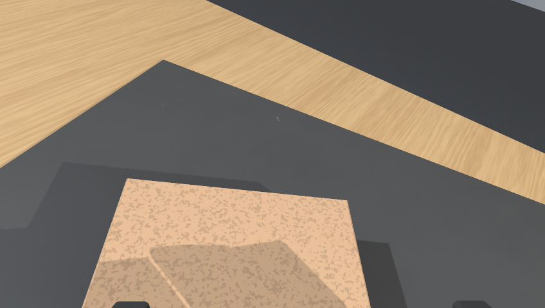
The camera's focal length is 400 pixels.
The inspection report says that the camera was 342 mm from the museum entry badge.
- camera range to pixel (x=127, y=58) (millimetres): 291
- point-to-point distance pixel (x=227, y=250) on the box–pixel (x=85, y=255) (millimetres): 65
